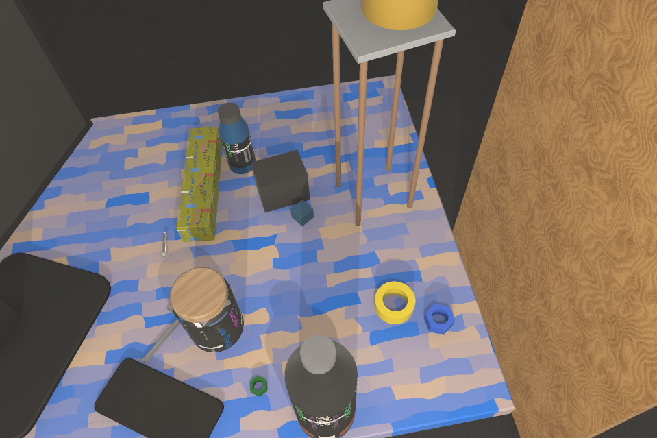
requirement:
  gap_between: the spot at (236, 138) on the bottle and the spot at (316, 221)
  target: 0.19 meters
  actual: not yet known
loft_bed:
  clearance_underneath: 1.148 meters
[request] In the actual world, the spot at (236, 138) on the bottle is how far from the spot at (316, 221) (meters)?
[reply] 0.164
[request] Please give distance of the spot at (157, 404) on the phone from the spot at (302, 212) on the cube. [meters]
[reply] 0.305
